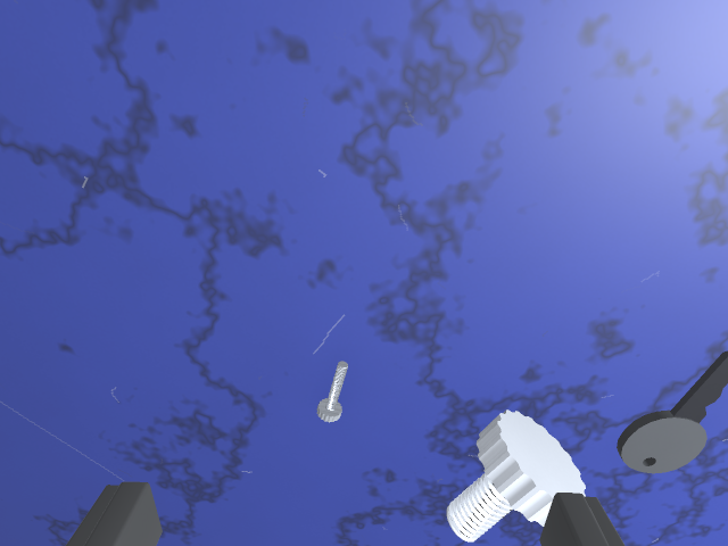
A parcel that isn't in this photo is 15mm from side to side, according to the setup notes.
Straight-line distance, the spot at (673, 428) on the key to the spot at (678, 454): 12mm.
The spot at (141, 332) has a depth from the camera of 119mm.
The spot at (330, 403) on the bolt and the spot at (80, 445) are 87mm apart.
